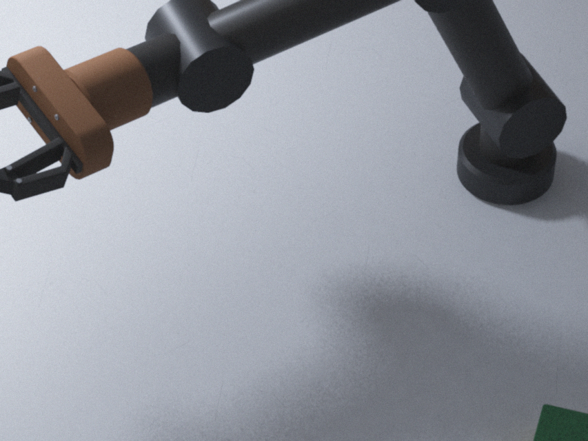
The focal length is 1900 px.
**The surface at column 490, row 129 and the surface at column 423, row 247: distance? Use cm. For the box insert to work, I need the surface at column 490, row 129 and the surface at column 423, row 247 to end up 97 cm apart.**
13 cm.

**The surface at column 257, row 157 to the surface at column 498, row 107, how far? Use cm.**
26 cm.

